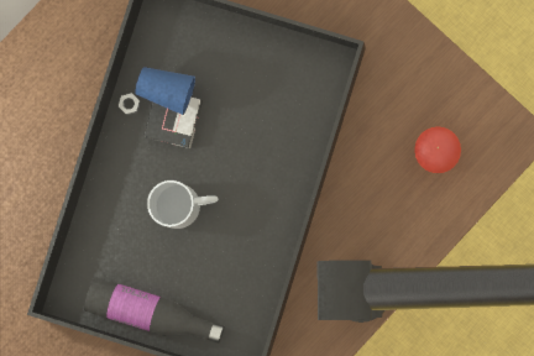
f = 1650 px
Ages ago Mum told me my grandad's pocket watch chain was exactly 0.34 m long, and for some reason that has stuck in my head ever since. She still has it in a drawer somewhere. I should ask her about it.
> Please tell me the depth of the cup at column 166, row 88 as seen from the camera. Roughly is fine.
The depth is 2.7 m.
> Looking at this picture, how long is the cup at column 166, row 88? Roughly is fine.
I make the cup at column 166, row 88 about 0.1 m.
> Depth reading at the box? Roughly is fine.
About 2.8 m from the camera.
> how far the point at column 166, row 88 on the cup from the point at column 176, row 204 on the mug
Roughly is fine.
0.2 m or so.
